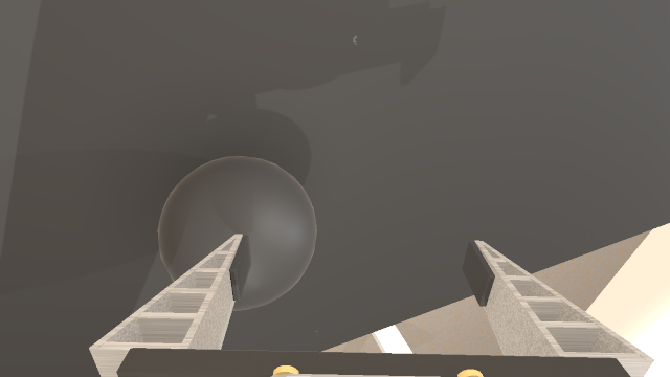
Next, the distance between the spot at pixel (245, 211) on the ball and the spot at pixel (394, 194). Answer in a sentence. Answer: From the spot at pixel (245, 211) on the ball to the spot at pixel (394, 194) it is 5 in.
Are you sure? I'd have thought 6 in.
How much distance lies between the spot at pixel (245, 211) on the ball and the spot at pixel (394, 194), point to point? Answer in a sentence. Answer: The vector from the spot at pixel (245, 211) on the ball to the spot at pixel (394, 194) has a length of 5 in.
